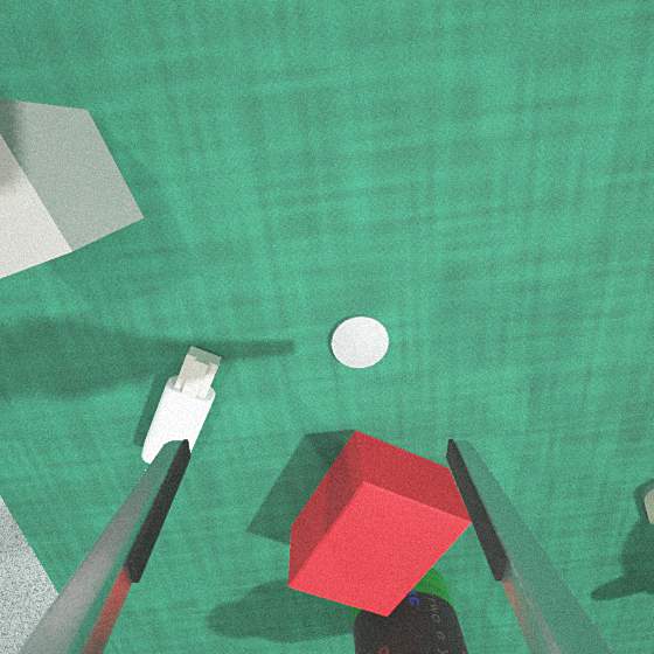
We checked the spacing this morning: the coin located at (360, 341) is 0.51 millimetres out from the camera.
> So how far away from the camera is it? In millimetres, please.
That 0.51 millimetres doesn't fit this picture. I'd estimate 154 millimetres.
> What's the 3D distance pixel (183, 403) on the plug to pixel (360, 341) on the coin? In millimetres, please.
68 millimetres
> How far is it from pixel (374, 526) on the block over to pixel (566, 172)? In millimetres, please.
139 millimetres
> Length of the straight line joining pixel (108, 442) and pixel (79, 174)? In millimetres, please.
111 millimetres
